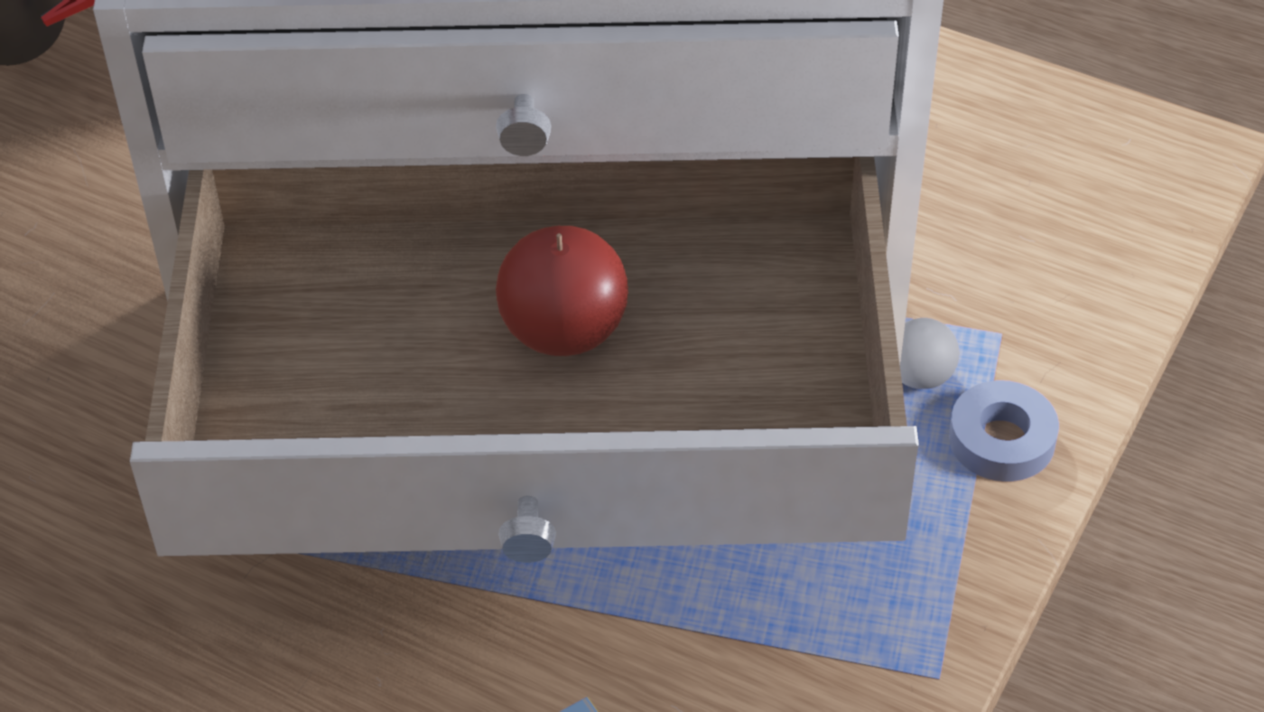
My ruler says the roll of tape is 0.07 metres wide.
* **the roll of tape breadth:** 0.07 metres
